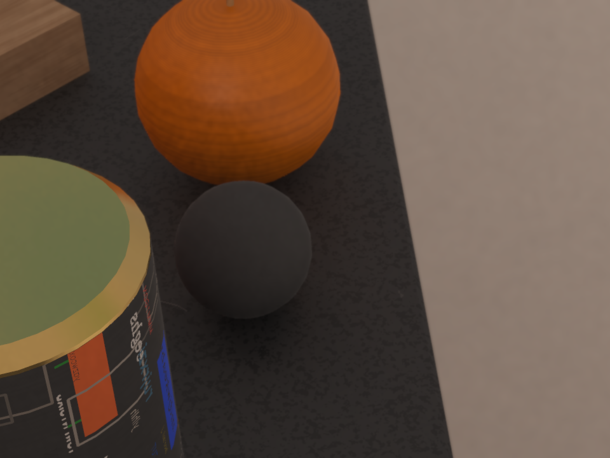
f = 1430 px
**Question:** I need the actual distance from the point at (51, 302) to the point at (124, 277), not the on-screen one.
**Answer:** 17 mm

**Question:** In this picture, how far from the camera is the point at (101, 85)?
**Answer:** 558 mm

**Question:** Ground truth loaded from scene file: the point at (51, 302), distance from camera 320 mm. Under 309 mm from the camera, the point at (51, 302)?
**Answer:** No

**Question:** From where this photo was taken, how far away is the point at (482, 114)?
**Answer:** 1843 mm

